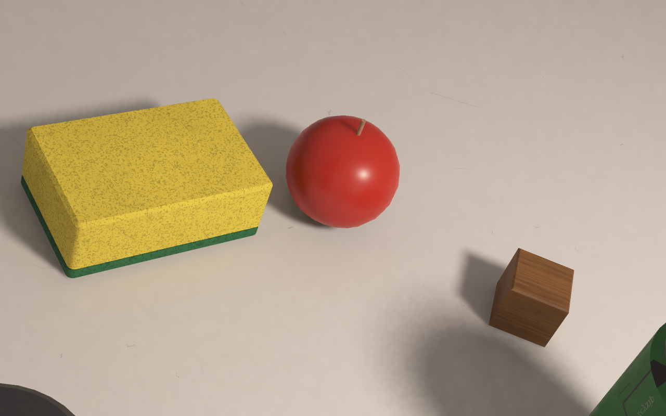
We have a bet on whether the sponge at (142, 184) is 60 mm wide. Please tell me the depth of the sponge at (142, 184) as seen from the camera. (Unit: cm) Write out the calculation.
Real size ≈ 8.0 cm
Edges: (129, 111), (164, 256)
Size in the image = √((164 - 129)² + (256 - 111)²) = 149 px
Focal length ≈ 1100 px
Distance = focal length · real size / size in the image = 1100 · 8.0 / 149 = 59.1 cm
